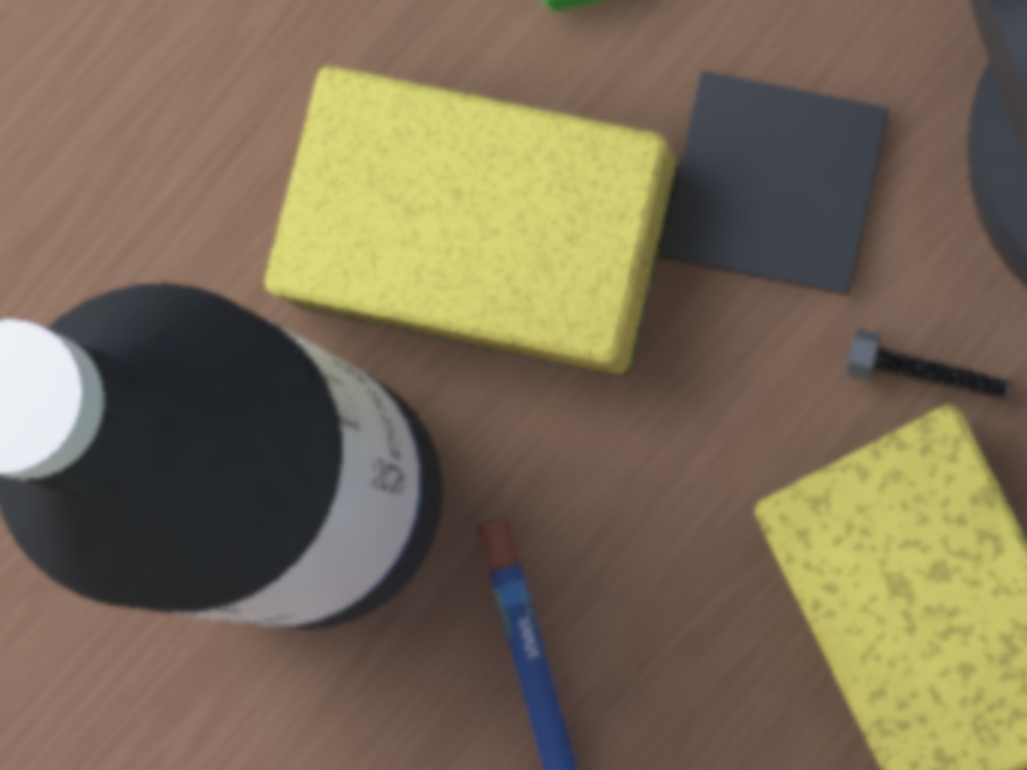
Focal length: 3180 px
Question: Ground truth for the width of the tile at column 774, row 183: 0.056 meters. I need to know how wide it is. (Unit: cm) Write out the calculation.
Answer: True size = 5.6 cm, as given
There's nothing to calculate: the width is 5.6 cm.
